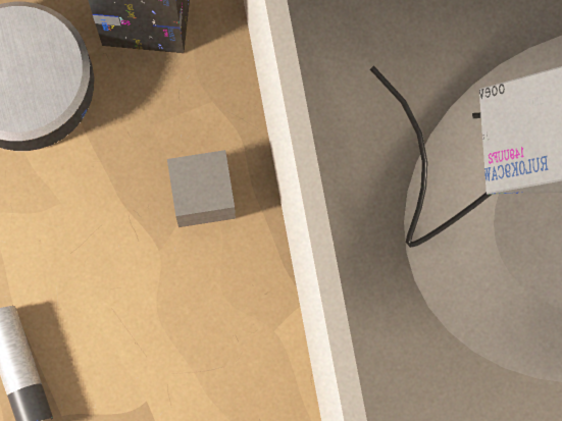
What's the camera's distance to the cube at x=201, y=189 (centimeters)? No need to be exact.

103

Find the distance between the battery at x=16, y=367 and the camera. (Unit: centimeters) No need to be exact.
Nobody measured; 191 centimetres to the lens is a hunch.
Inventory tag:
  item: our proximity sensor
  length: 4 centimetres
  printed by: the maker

102

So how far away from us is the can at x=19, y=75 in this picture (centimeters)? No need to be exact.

104

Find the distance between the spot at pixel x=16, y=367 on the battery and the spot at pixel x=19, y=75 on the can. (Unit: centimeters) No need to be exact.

17

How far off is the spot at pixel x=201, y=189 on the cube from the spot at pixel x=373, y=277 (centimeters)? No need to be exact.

12

